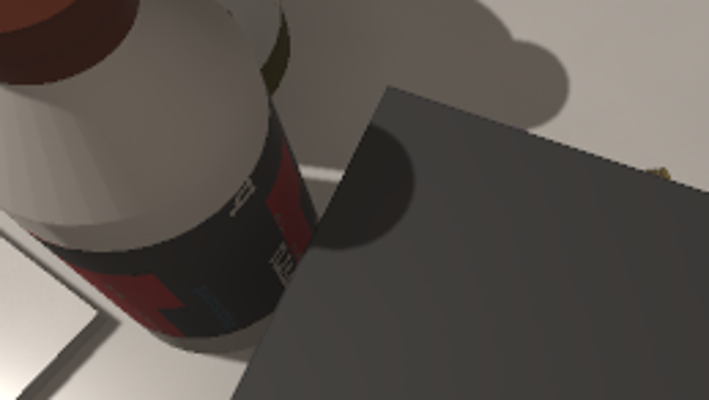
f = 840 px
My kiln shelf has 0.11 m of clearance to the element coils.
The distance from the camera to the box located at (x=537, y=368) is 0.16 m.
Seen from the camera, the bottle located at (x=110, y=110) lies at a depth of 0.149 m.
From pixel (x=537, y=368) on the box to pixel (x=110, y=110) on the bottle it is 0.089 m.
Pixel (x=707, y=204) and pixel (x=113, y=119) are 0.116 m apart.
